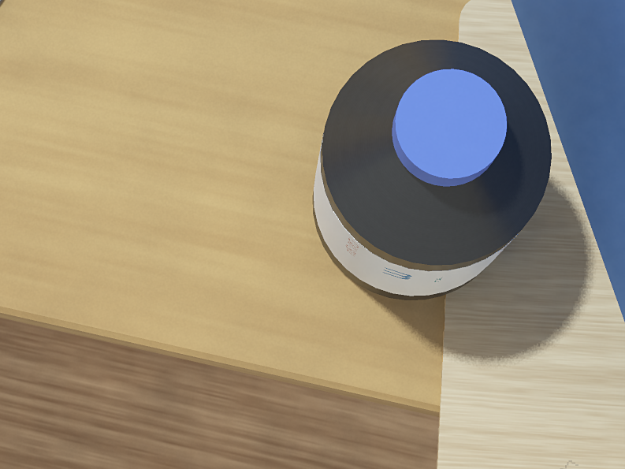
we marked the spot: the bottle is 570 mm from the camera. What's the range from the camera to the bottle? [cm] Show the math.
Depth ≈ 57.0 cm (as stated)
There's nothing to calculate: the depth is 57.0 cm.
